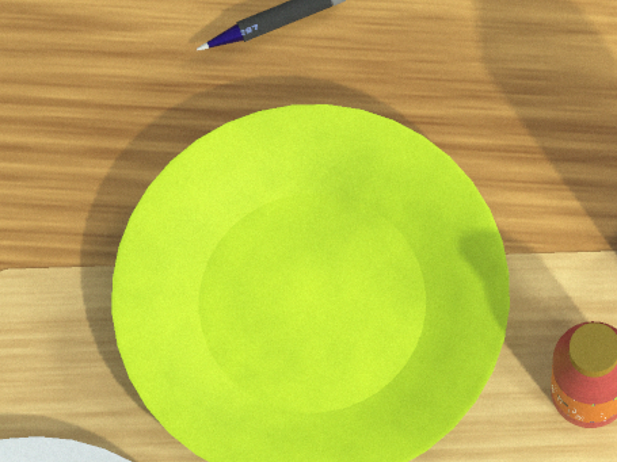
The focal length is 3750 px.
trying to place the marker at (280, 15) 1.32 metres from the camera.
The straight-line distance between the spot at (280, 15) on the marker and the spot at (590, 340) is 0.32 metres.
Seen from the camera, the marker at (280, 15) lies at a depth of 2.37 metres.
